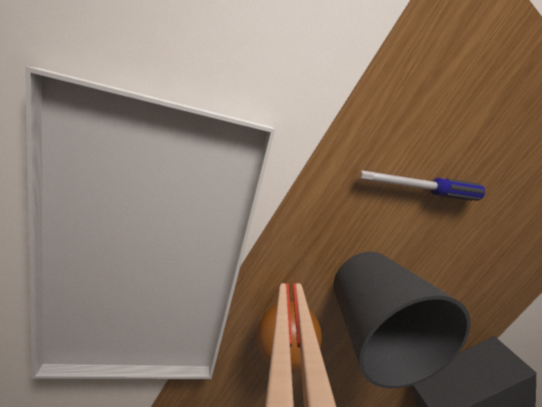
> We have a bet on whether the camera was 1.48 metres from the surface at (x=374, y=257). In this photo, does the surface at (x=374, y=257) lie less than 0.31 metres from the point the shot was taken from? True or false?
true
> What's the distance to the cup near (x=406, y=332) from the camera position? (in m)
0.25 metres
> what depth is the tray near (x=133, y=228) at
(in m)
0.21 metres
